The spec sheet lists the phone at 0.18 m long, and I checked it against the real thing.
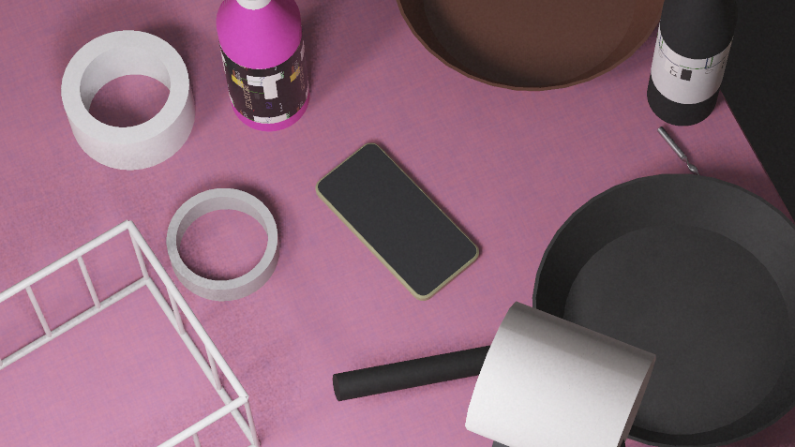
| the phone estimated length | 0.18 m |
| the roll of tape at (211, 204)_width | 0.12 m |
